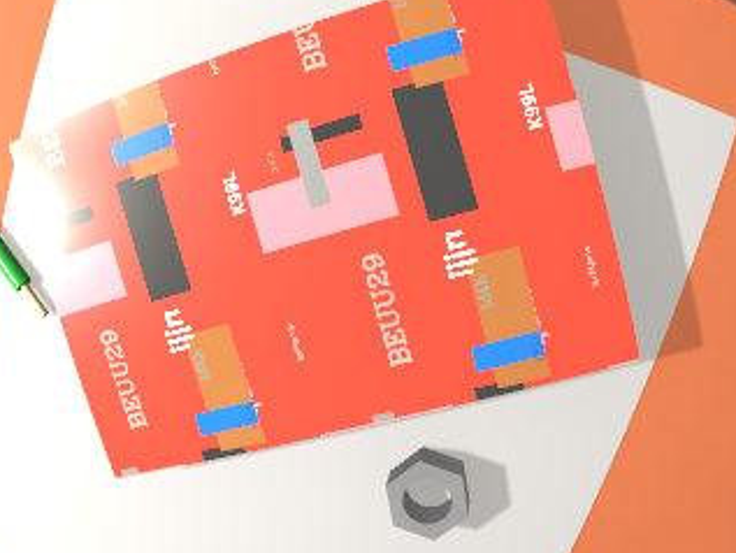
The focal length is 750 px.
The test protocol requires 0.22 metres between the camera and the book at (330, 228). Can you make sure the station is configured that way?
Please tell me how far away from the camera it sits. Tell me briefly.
Roughly 0.28 metres from the viewpoint.
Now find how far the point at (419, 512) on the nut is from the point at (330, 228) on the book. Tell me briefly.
roughly 0.127 metres
